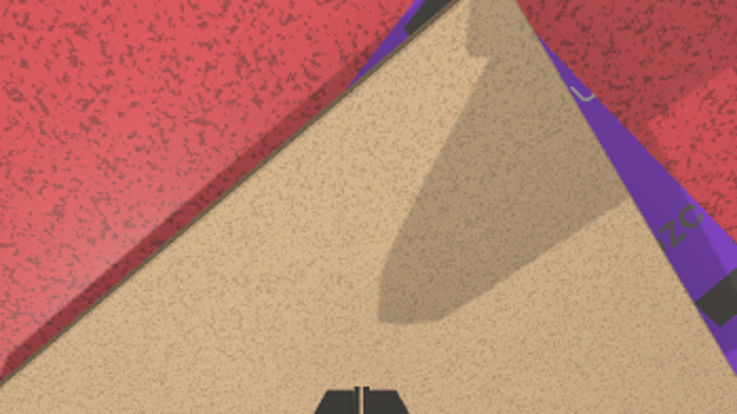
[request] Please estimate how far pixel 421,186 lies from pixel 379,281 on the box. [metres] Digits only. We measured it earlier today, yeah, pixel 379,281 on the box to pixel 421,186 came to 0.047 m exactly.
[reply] 0.047
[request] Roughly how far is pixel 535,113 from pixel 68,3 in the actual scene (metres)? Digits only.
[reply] 0.199
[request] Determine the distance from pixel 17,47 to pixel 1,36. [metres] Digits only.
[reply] 0.007
